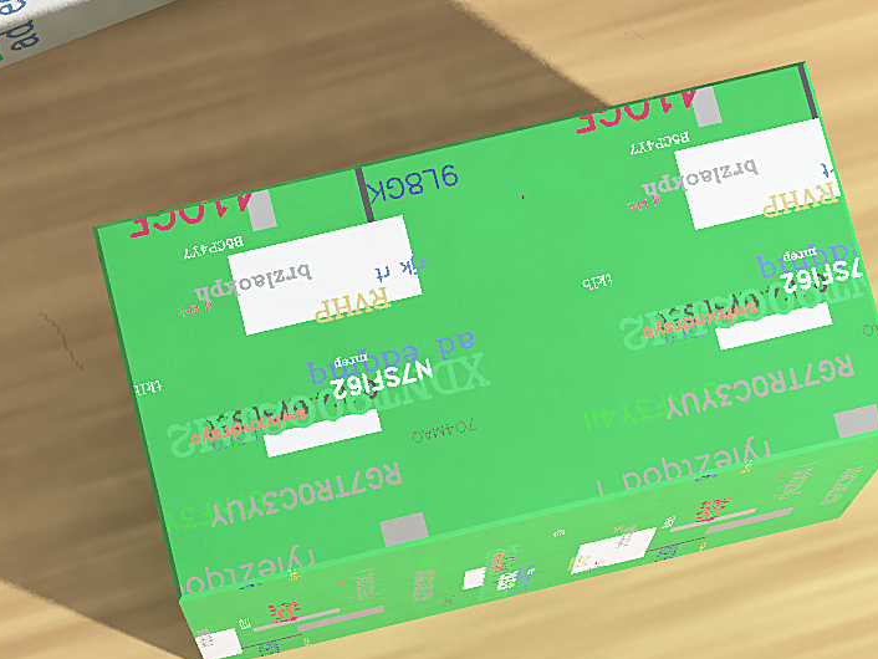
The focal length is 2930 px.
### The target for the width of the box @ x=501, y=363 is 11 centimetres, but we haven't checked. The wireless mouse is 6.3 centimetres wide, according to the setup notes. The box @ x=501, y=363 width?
11.9 centimetres

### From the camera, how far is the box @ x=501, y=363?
46.5 centimetres

